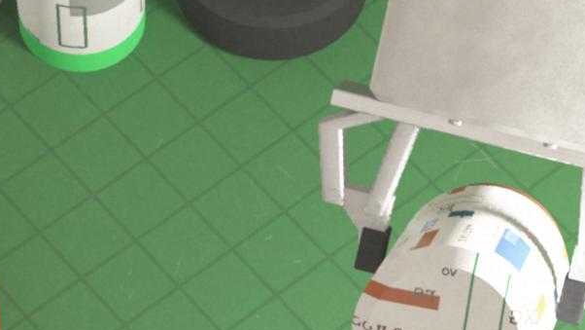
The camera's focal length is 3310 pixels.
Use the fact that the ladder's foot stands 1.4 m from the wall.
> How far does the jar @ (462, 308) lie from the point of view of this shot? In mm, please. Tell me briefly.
Depth: 1109 mm.
